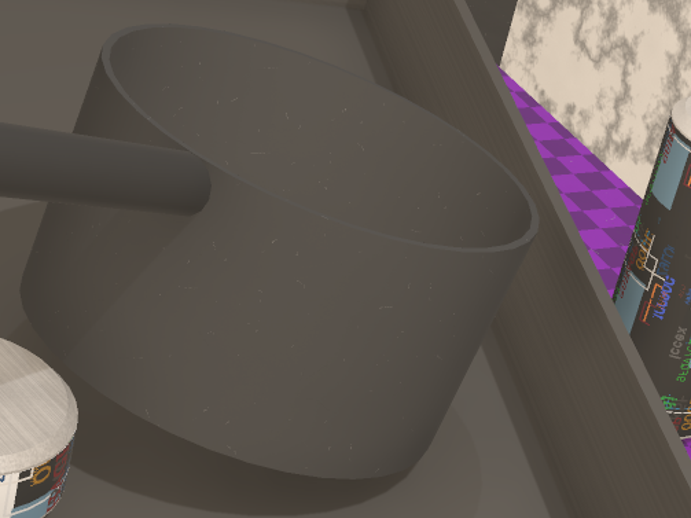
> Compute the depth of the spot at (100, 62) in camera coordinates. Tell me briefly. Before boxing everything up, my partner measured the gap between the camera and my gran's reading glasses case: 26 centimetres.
It's about 86.4 centimetres away.
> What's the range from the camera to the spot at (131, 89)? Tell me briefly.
92.8 centimetres from the camera.
